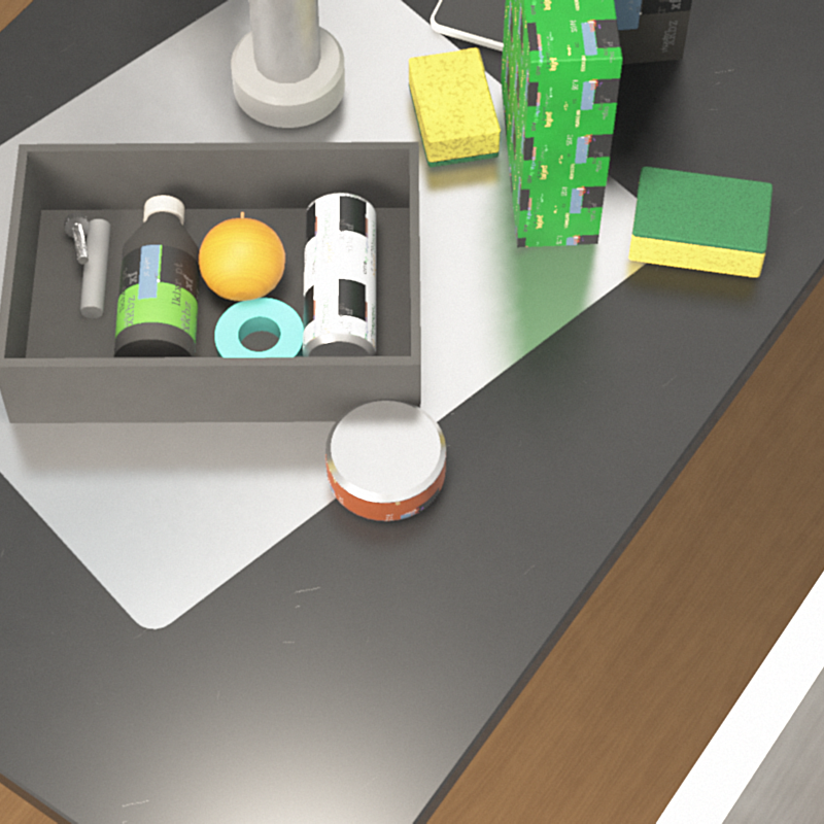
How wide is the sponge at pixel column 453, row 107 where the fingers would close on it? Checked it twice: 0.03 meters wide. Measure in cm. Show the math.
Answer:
Physical size = 3.0 cm (from the question)
There's nothing to calculate: the width is 3.0 cm.
